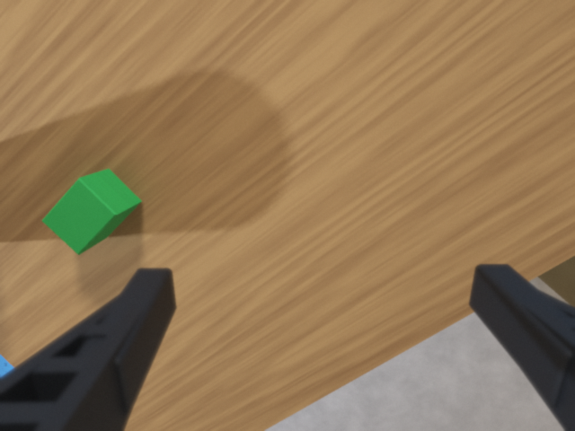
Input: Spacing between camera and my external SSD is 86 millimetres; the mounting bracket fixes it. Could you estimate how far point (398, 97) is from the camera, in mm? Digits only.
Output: 213
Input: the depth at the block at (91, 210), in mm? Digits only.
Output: 217
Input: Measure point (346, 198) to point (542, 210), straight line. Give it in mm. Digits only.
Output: 109
